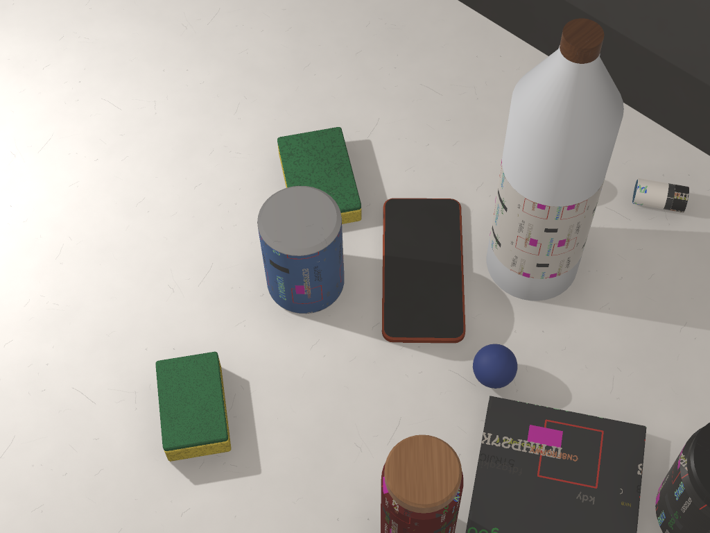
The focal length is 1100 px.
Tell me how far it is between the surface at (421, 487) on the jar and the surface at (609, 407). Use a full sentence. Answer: Going straight from the surface at (421, 487) on the jar to the surface at (609, 407) covers 26.5 cm.
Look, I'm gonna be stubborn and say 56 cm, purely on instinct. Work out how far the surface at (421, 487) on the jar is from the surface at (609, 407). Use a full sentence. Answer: Measured point to point, the surface at (421, 487) on the jar and the surface at (609, 407) are 26.5 cm apart.
